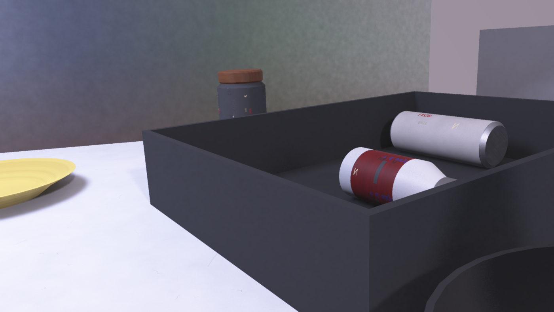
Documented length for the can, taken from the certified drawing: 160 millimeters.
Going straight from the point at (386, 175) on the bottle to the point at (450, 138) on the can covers 213 millimeters.
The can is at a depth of 613 millimeters.
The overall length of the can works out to 160 millimeters.
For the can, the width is 60 millimeters.
